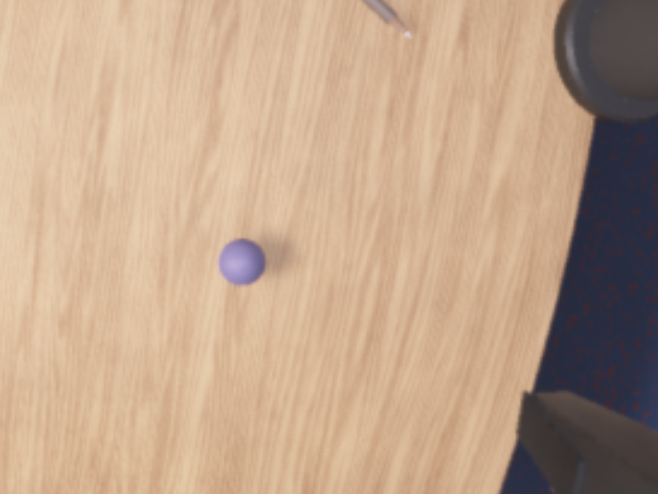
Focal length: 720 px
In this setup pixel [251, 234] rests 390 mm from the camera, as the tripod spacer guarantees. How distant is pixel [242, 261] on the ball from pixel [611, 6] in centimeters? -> 24.5
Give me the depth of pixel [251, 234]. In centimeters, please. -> 39
